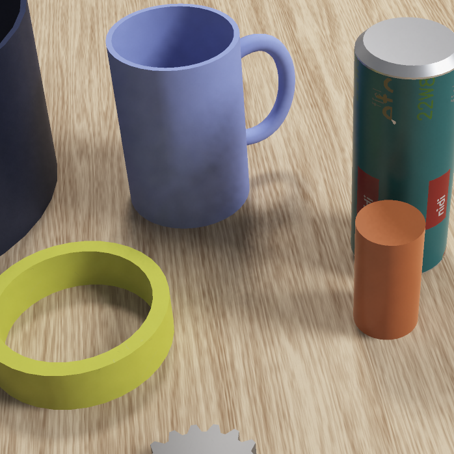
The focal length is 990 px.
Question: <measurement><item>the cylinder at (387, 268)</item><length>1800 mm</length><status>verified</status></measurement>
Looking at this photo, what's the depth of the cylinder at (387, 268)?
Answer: 472 mm

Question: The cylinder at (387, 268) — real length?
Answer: About 72 mm, going by the photo. Is 1800 mm a typo?

